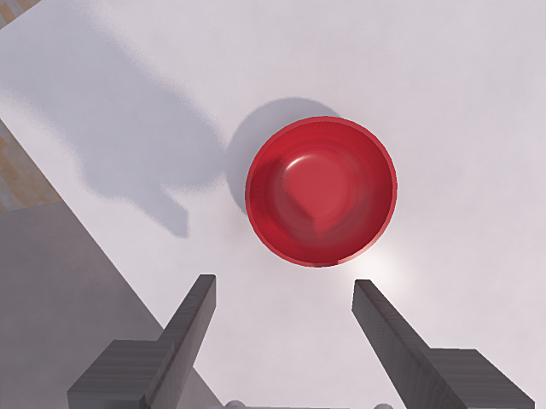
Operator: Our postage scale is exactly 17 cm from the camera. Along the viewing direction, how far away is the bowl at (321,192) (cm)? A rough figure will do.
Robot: 17
